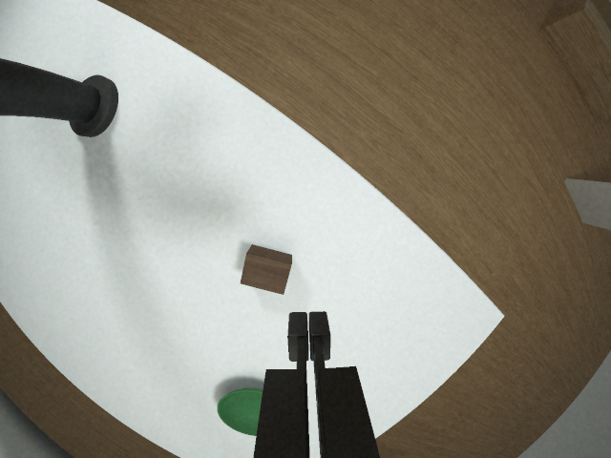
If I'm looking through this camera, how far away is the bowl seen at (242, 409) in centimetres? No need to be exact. 38cm
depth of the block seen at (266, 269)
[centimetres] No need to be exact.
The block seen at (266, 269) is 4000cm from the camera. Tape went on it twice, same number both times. I think there's been a mix-up: it looks like 29cm, not 4000cm.
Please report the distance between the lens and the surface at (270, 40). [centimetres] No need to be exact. 107cm
